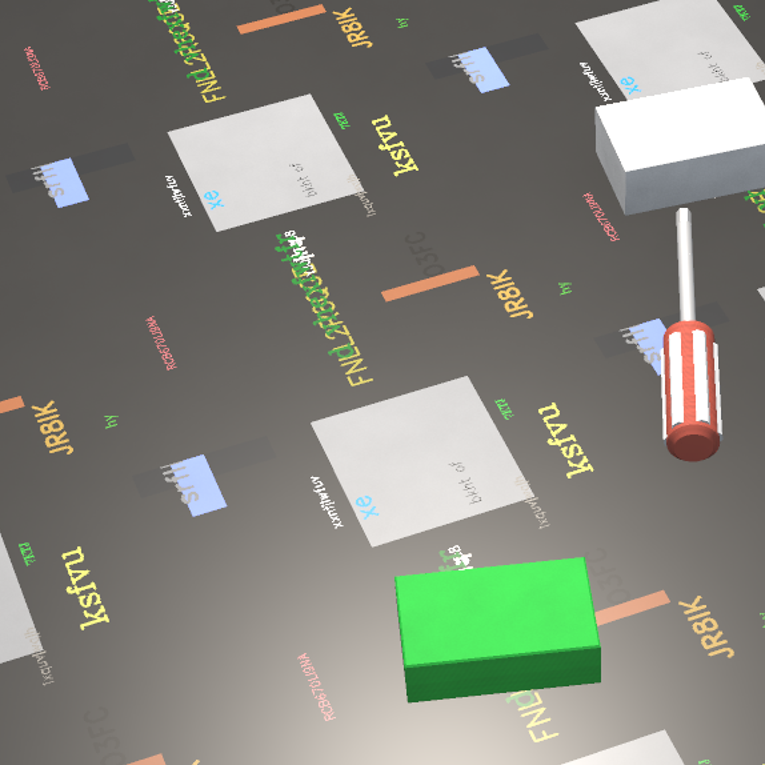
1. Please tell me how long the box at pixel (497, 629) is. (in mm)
Roughly 78 mm
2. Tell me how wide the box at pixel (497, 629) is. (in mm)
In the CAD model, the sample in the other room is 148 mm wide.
Roughly 52 mm
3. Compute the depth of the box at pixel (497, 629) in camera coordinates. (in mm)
Roughly 1077 mm
